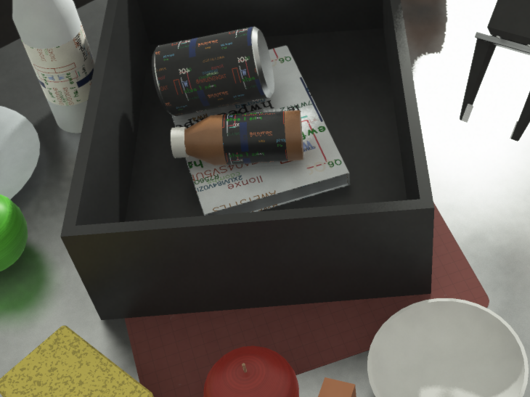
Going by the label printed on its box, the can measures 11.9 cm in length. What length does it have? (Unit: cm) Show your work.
Actual size ~ 11.9 cm, as given
No estimate is needed, so the answer is 11.9 cm.
